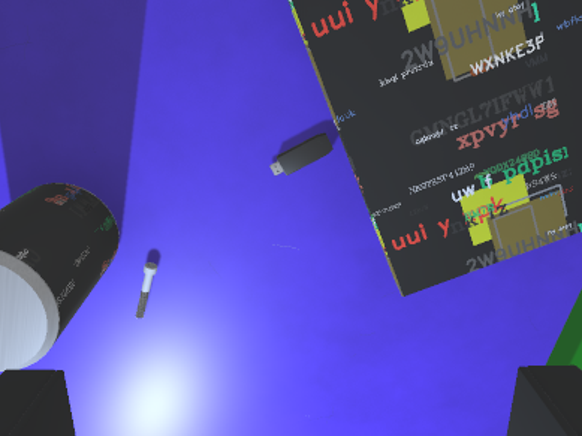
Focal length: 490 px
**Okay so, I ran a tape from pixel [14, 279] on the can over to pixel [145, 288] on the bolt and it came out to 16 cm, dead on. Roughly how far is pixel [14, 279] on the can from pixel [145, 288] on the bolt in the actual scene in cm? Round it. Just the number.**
16

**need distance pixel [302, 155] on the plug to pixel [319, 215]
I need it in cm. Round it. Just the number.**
6

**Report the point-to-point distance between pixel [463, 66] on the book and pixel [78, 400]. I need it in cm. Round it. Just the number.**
49

